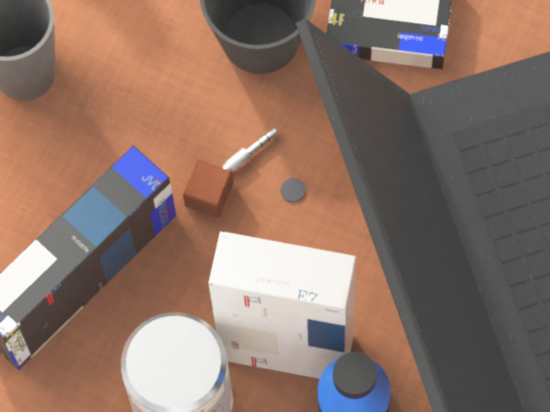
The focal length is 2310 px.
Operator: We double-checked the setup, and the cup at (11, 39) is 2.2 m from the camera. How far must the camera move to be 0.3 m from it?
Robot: 1.9 m
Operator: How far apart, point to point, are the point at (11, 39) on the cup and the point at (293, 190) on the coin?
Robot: approximately 0.31 m
